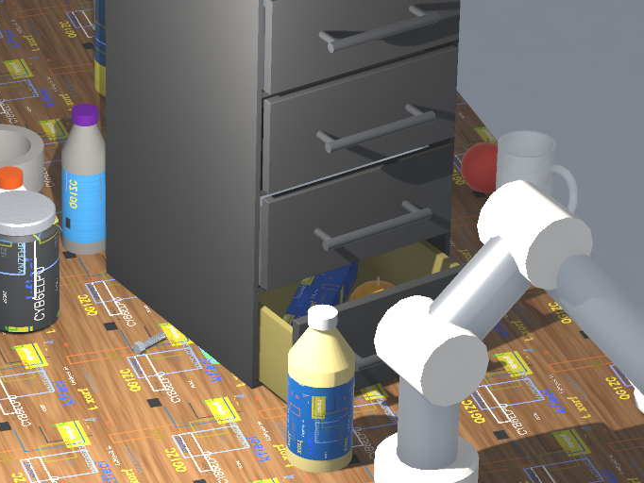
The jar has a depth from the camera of 4.4 m.
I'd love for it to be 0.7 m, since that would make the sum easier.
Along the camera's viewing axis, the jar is 4.4 m out.
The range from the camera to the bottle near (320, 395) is 4.2 m.
